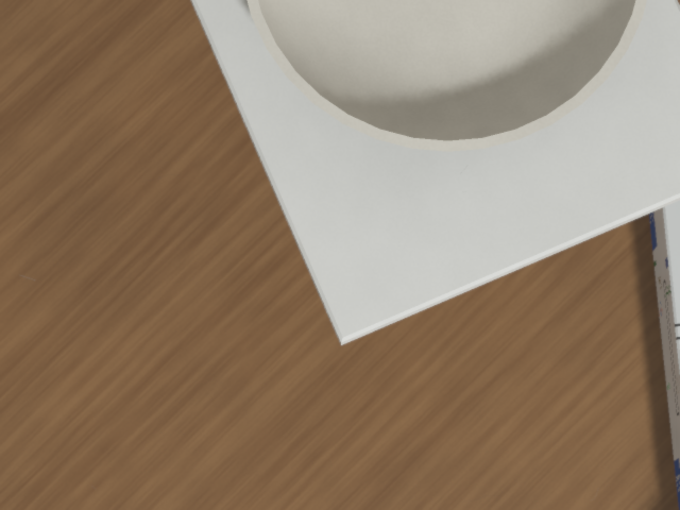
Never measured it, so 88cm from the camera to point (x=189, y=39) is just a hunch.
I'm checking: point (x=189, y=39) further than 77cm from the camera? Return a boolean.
true
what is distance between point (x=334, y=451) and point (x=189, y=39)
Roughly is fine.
17cm
